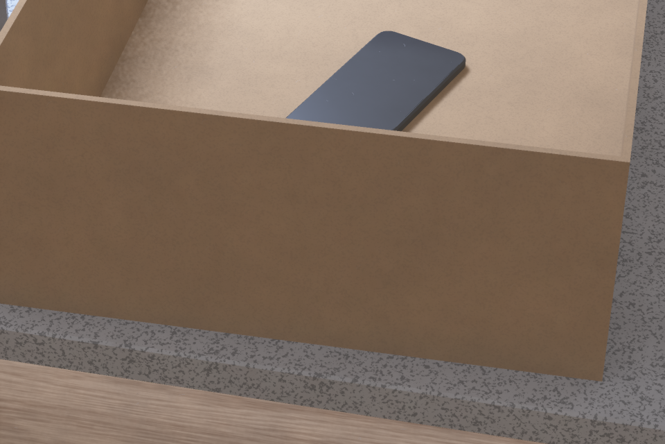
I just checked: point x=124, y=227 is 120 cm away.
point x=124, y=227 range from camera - 120 cm
